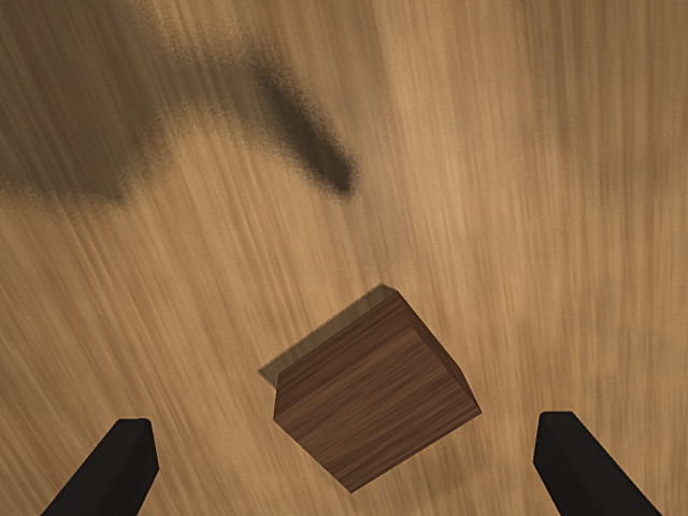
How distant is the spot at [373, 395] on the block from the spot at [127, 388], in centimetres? 13.1cm.
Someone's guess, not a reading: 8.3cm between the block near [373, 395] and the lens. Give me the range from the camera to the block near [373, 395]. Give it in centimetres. 21.4cm.
